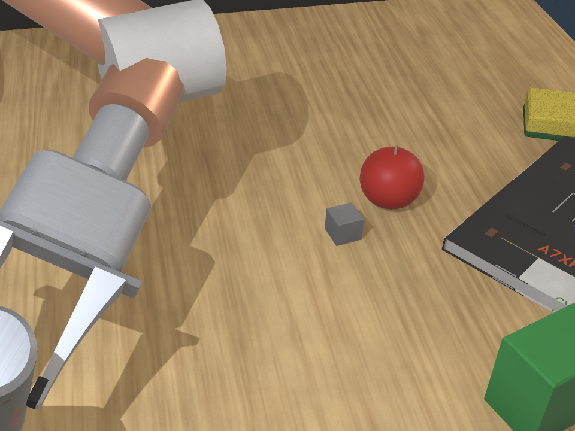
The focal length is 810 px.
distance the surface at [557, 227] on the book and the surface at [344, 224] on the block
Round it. About 20 cm apart.
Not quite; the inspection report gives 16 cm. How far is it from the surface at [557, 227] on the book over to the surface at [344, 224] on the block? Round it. Straight line: 16 cm.
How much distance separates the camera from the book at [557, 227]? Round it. It's 61 cm away.
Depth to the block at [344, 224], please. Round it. The depth is 60 cm.
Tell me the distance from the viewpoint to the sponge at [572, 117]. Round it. It's 71 cm away.
